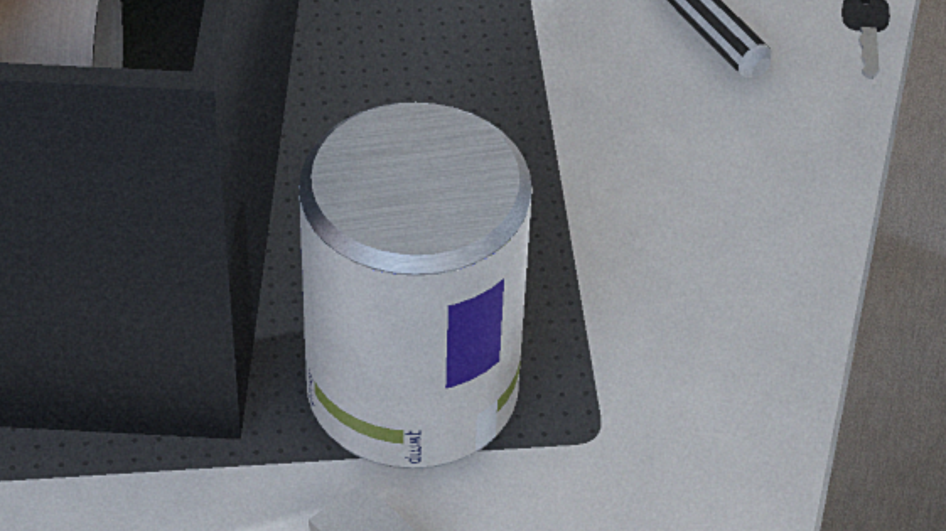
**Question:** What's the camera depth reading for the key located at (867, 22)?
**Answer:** 97.1 centimeters

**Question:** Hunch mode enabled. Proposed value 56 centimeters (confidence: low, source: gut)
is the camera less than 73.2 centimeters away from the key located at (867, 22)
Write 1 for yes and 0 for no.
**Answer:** 0

